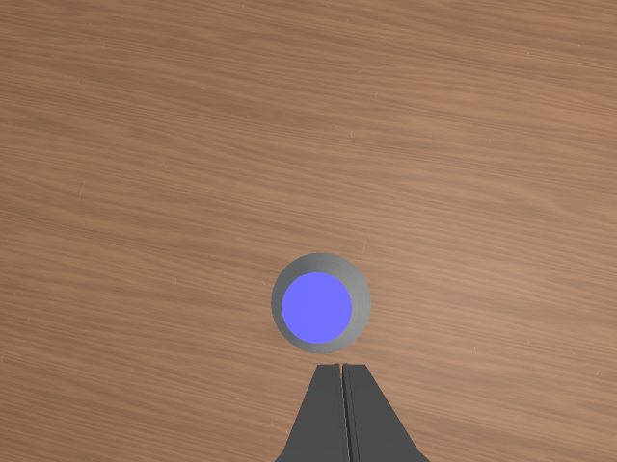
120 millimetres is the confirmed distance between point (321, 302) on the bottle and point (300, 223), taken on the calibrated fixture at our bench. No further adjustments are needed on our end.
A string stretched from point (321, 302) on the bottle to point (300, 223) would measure 120 millimetres.
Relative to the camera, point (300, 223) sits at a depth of 270 millimetres.
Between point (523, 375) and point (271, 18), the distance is 263 millimetres.
